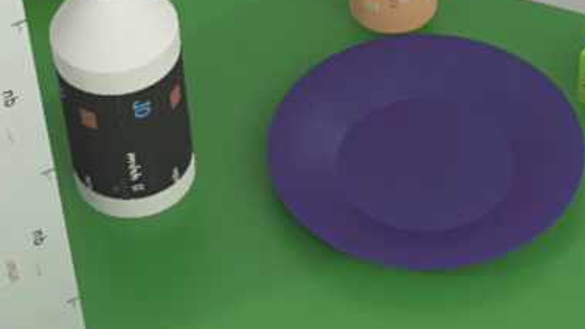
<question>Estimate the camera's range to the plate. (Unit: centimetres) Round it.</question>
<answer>About 107 cm.</answer>
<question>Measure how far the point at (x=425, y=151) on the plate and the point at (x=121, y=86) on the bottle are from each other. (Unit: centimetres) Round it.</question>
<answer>About 19 cm.</answer>
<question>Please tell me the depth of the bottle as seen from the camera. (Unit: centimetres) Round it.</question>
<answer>About 98 cm.</answer>
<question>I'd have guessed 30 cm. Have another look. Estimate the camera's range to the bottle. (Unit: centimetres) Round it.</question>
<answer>About 98 cm.</answer>
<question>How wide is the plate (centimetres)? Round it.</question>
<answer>About 17 cm.</answer>
